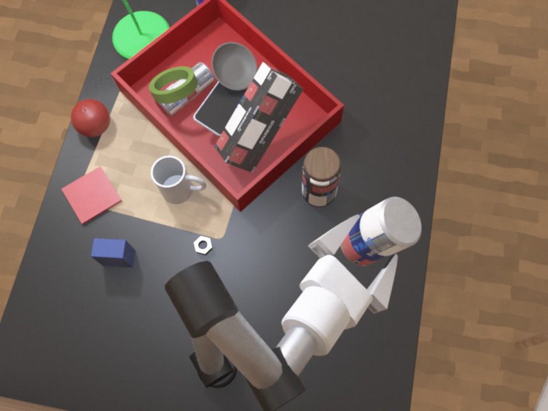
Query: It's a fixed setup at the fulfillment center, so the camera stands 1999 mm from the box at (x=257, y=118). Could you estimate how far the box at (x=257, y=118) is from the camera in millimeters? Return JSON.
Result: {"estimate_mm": 1999}
